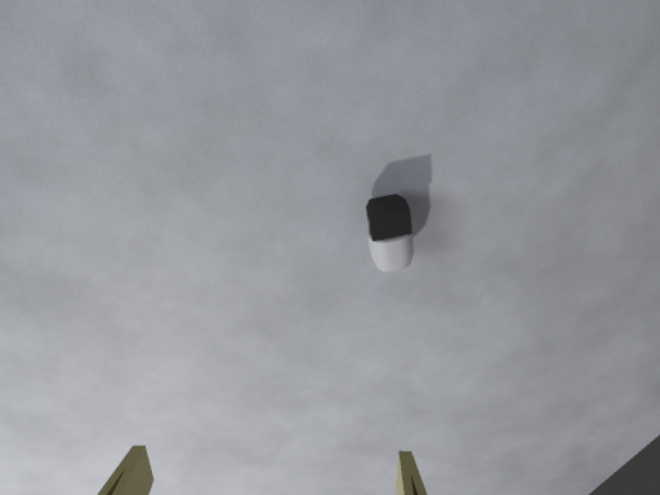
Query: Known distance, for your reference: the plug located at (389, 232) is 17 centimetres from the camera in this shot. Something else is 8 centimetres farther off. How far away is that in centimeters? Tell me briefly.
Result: Going by the figure you gave, it's 25 centimetres.
